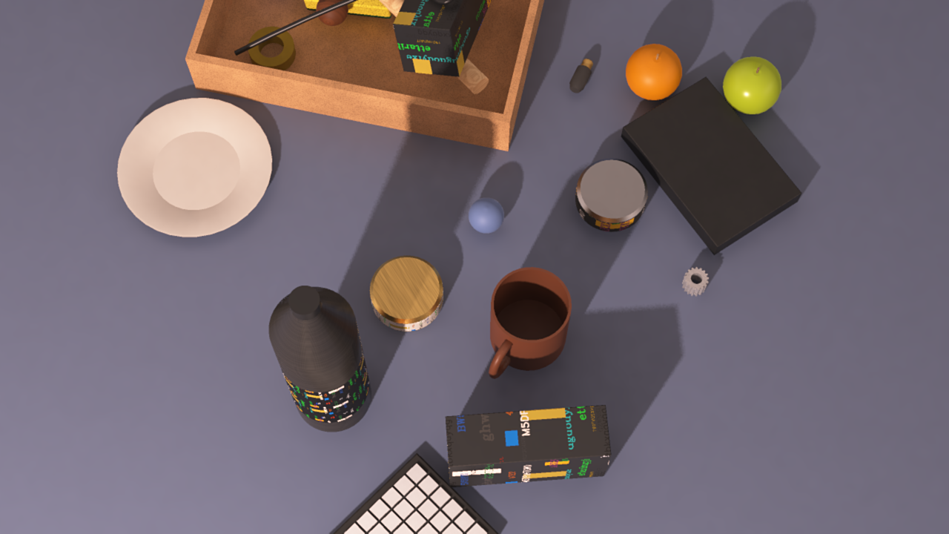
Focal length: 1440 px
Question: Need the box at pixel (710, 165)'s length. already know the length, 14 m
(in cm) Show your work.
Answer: 14 m can't be right, so I'll go by the picture.
Distance ≈ 174.2 cm
Endpoints: (663, 103), (759, 225)
Span in pixels = √((759 - 663)² + (225 - 103)²) = 155 px
True span = distance × span in pixels / focal length = 174.2 × 155 / 1440 = 18.8 cm
